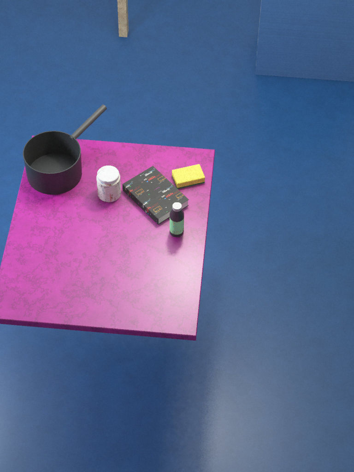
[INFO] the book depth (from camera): 3.75m.
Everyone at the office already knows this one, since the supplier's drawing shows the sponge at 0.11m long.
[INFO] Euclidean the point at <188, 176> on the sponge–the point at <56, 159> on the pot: 0.49m.
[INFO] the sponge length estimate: 0.11m.
